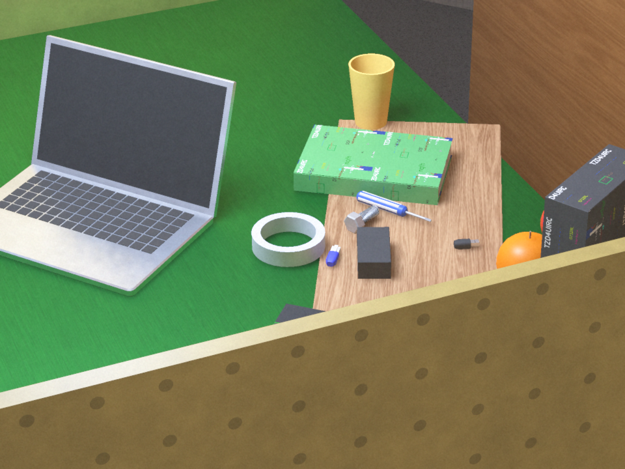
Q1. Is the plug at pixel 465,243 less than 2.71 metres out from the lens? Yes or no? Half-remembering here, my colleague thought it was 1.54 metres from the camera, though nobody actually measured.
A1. Yes

